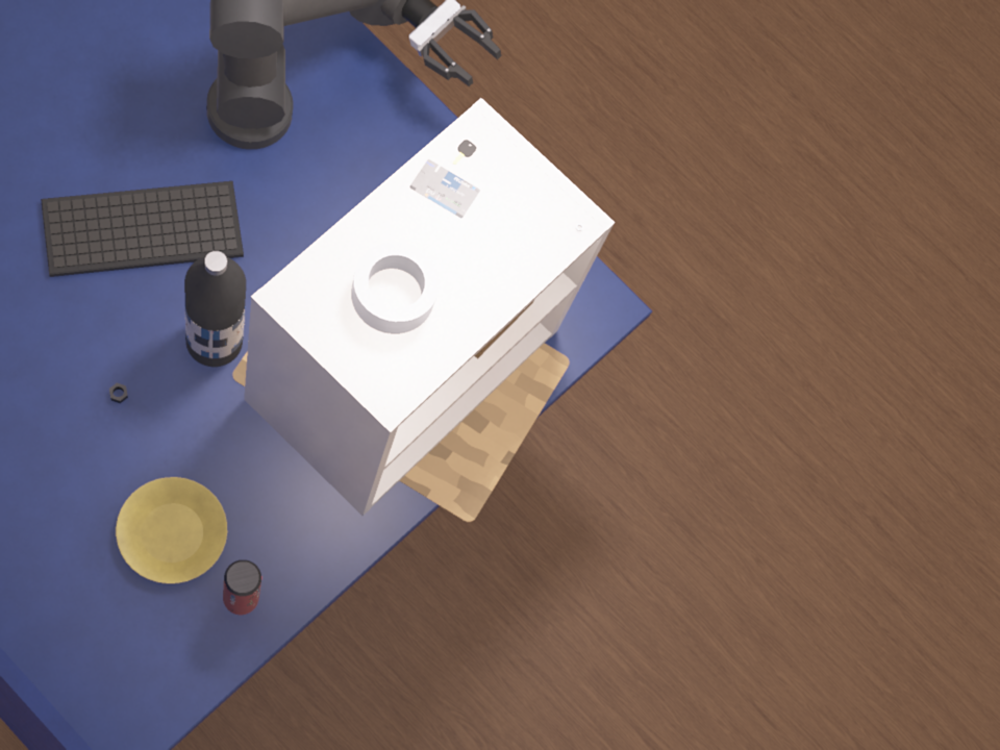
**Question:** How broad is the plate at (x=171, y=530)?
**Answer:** About 0.16 m

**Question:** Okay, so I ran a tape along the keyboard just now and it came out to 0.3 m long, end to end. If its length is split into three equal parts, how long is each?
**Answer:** 0.1 m

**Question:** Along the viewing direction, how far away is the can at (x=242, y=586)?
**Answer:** About 2.46 m

